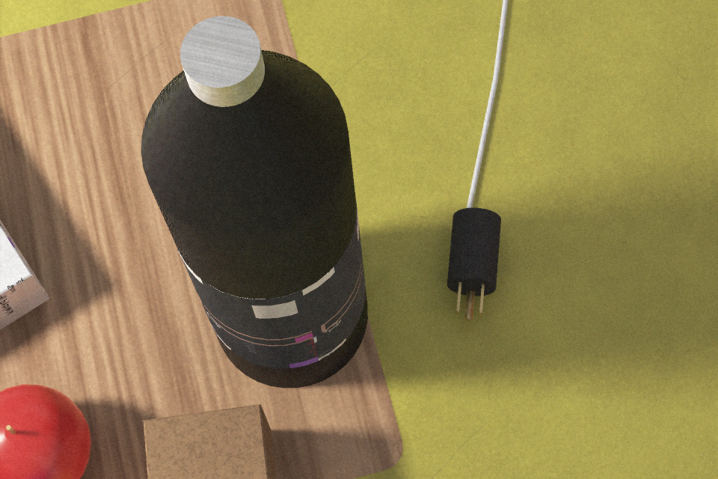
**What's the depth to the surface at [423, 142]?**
85.9 cm.

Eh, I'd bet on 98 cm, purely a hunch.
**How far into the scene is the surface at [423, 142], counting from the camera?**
85.9 cm.

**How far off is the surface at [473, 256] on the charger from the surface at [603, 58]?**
16.5 cm.

